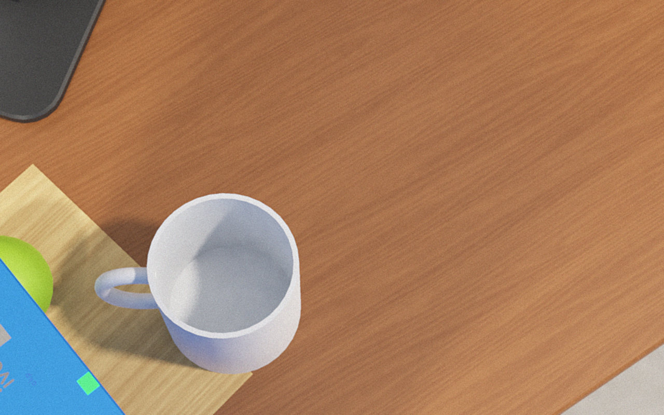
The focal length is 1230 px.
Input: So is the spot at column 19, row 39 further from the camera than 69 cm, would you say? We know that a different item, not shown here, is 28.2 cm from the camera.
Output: Yes.
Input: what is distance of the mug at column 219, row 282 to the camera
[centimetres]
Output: About 80.1 cm.
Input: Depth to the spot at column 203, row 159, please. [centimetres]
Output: Somewhere near 83.6 cm.
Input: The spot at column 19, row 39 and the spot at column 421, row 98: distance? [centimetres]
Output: Just about 28.1 cm.
